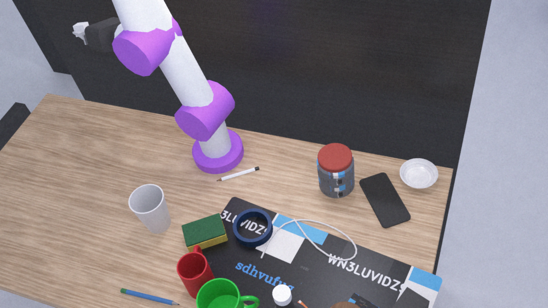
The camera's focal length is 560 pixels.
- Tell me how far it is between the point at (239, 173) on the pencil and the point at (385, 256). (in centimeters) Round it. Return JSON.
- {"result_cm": 43}
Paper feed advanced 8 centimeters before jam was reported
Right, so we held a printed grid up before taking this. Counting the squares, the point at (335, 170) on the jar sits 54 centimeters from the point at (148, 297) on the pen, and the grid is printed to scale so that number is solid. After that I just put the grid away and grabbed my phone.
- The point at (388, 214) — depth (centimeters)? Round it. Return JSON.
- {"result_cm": 139}
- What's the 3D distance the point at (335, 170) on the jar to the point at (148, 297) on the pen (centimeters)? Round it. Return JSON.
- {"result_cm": 54}
